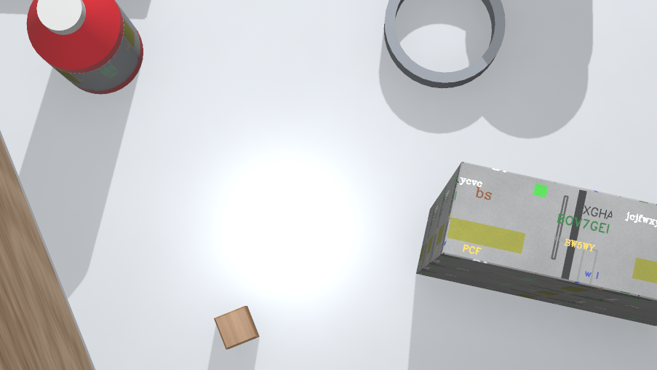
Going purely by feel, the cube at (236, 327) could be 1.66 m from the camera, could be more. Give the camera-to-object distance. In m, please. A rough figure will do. About 0.98 m
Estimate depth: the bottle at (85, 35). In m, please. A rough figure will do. About 0.89 m
